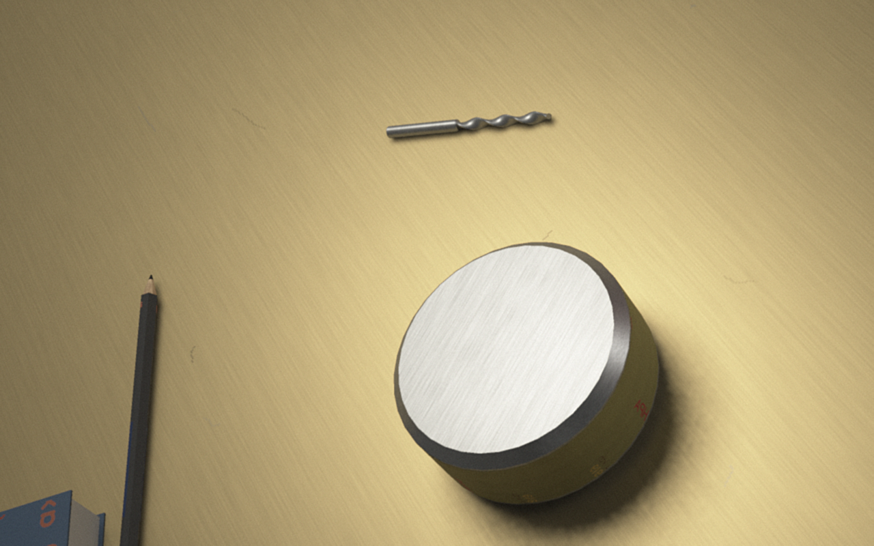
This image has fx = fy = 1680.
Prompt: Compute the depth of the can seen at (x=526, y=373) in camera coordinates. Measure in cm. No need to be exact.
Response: 54 centimetres.

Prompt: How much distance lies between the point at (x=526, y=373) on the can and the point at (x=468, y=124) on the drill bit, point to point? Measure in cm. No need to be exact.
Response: 15 centimetres.

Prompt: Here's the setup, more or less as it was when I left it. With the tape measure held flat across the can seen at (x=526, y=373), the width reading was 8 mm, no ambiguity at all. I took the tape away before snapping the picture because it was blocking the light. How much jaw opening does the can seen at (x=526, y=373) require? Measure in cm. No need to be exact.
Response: It looks closer to 8 centimetres, so I'd double-check that 8 mm.

